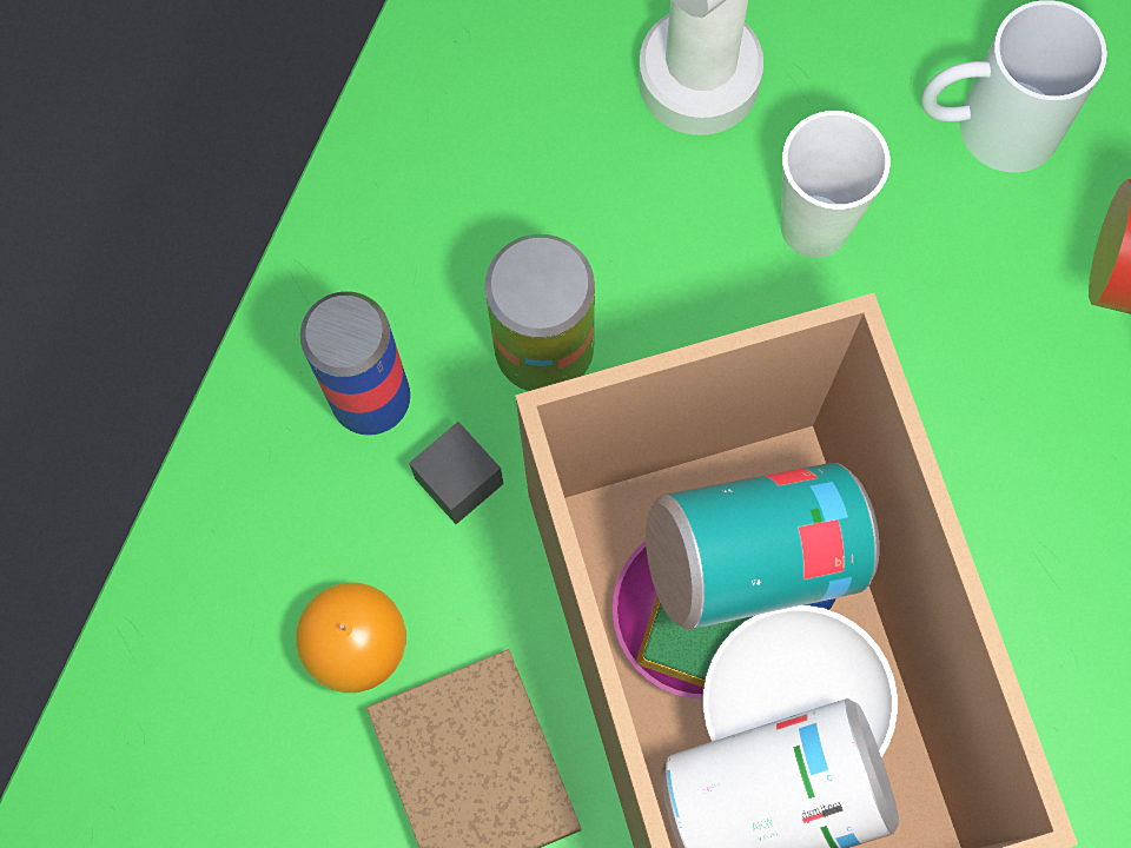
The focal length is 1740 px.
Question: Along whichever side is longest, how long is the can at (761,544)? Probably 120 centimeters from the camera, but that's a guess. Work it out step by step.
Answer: Depth ≈ 94.6 cm
Edge pixels: (649, 567), (875, 522)
Span in pixels = √((875 − 649)² + (567 − 522)²) = 230 px
True span = depth × span in pixels / focal length = 94.6 × 230 / 1740 = 12.5 cm
